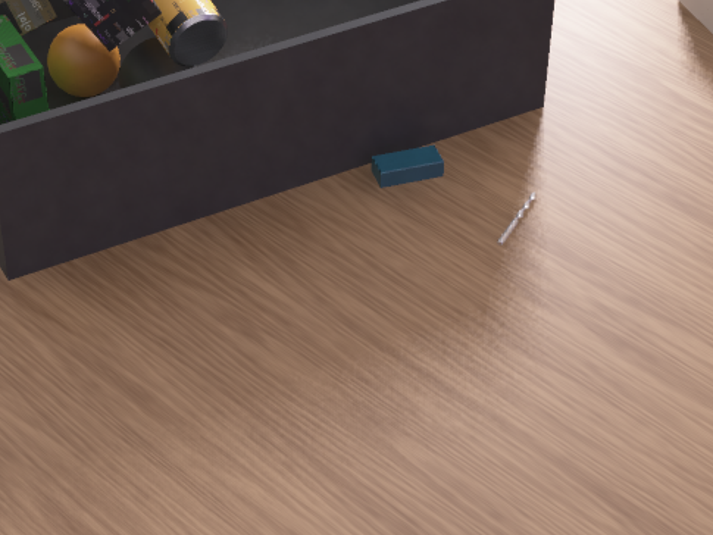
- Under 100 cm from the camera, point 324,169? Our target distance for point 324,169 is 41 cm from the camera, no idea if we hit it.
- No.
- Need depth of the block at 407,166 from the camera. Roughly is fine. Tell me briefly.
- Roughly 187 cm from the viewpoint.
